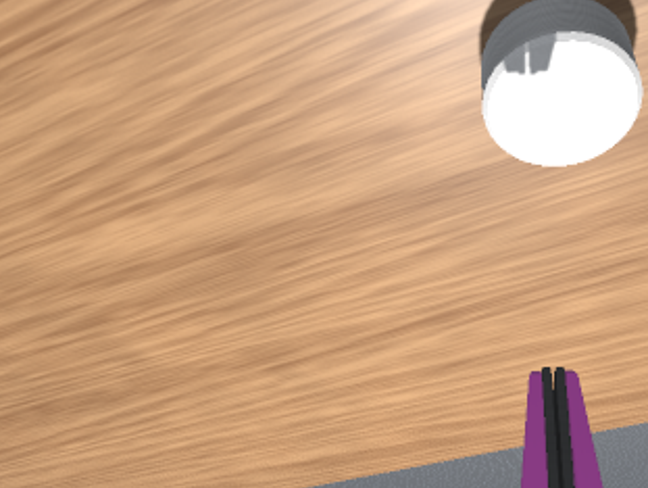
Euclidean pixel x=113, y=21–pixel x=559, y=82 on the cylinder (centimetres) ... 11.6
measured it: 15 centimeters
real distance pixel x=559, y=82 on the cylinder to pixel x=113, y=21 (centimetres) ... 15
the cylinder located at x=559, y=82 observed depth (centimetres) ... 19.4
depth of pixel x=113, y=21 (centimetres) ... 24.1
